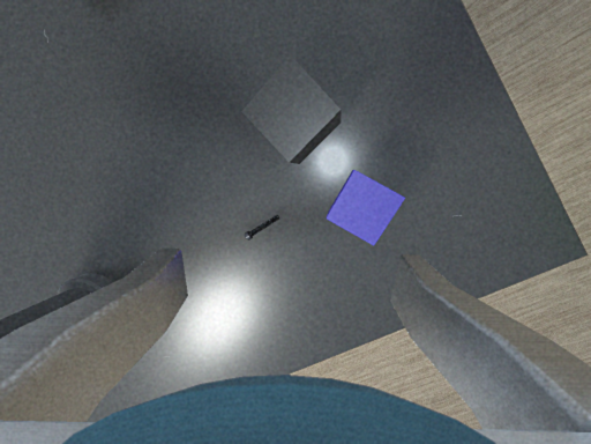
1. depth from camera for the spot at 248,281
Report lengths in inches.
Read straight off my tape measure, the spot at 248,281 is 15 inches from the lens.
15 inches
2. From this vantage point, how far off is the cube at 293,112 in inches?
approximately 10.2 inches
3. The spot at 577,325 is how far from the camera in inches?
approximately 55.3 inches
